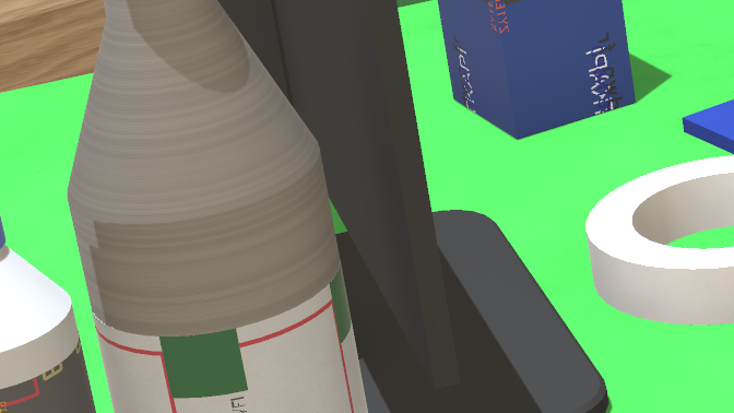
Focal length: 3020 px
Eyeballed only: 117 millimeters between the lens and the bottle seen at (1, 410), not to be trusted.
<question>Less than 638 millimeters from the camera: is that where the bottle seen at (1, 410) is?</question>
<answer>no</answer>
